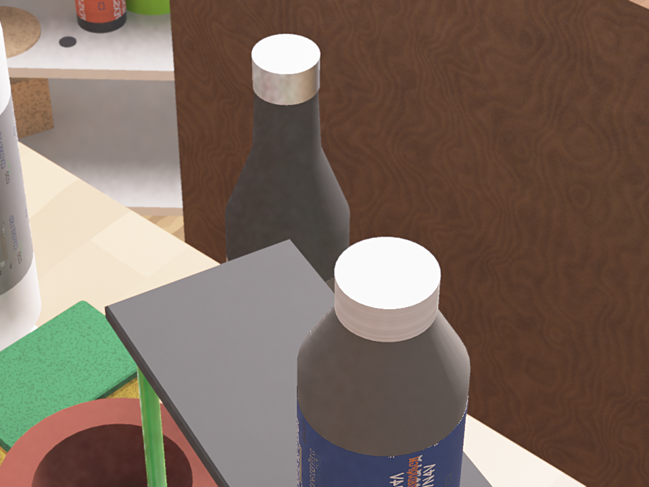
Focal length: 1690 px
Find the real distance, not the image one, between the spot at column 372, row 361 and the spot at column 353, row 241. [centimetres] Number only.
72.8
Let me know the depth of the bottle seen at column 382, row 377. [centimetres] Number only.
48.2
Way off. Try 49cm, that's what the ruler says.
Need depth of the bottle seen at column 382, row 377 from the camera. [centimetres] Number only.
49
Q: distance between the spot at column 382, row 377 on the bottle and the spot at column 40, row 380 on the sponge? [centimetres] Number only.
43.6
